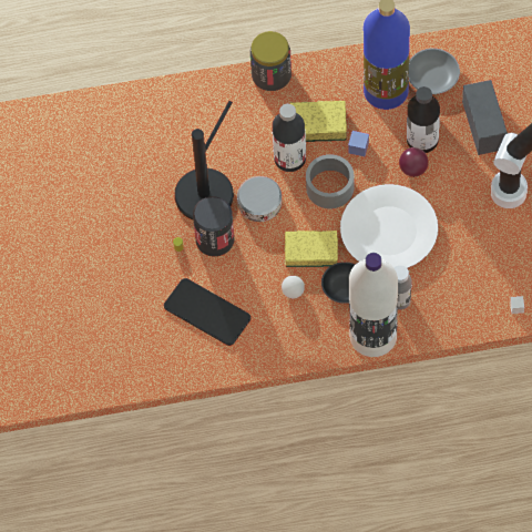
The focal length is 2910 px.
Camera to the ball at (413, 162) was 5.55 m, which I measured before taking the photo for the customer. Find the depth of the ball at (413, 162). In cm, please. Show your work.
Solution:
Distance from the camera = 555.0 cm (as stated)
No estimate is needed, so the answer is 555.0 cm.
